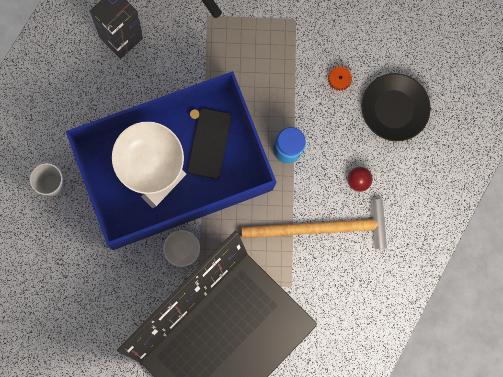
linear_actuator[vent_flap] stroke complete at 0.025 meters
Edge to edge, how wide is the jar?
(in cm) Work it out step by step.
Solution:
Distance from the camera ≈ 195.9 cm
Endpoints: (275, 140), (303, 150)
Span in pixels = √((303 − 275)² + (150 − 140)²) = 30 px
Focal length ≈ 910 px
True span = distance from the camera × span in pixels / focal length = 195.9 × 30 / 910 = 6.5 cm
